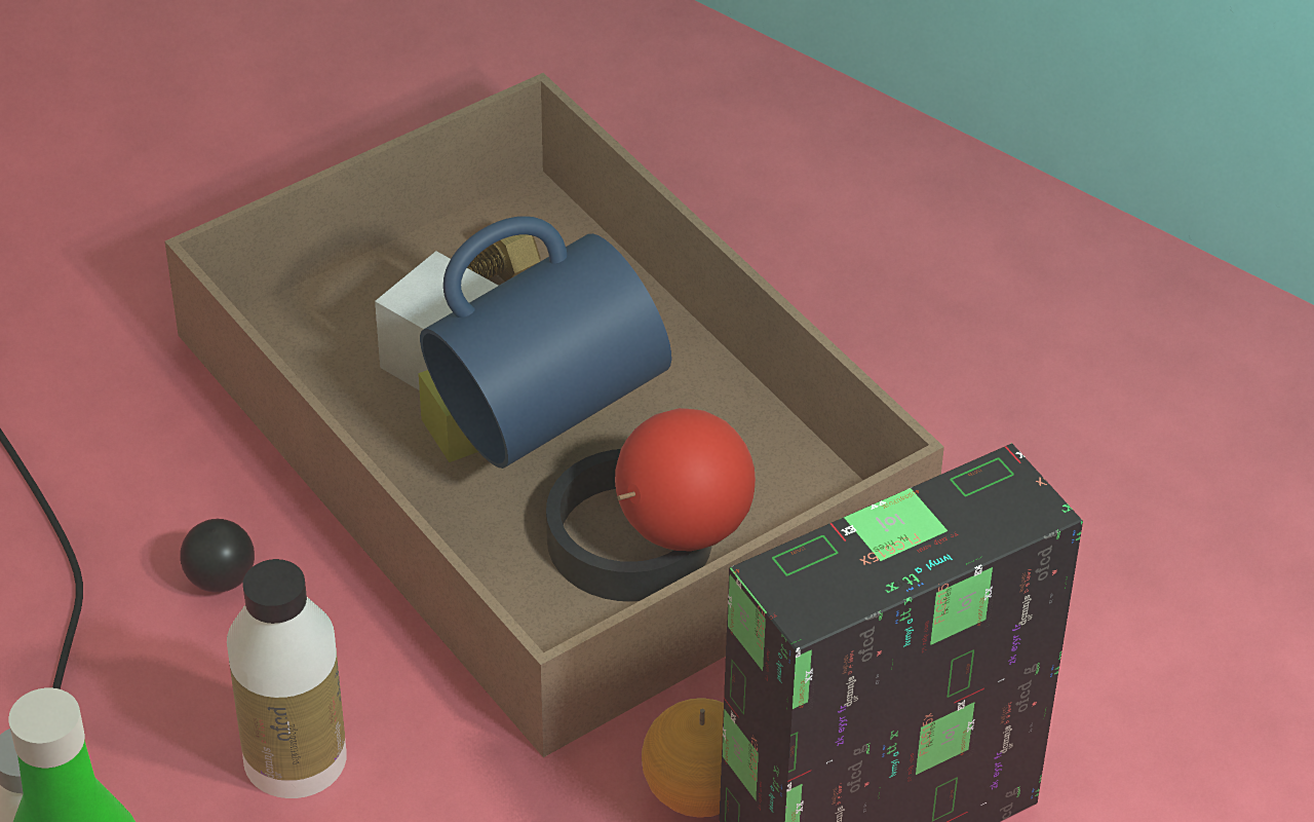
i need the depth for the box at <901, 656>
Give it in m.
1.41 meters
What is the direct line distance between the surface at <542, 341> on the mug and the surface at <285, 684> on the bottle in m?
0.25 meters
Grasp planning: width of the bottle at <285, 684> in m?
0.05 meters
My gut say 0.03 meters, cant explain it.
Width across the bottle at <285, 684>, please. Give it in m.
0.05 meters
